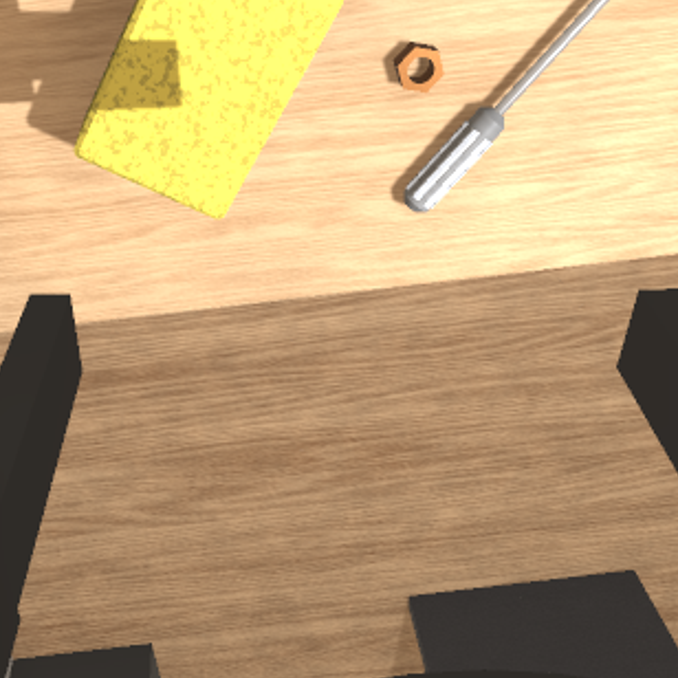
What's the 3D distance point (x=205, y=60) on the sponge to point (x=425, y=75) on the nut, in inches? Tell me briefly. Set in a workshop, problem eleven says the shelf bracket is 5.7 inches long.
roughly 3.6 inches
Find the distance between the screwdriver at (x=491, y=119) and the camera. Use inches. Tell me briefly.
Estimated at 12.8 inches.
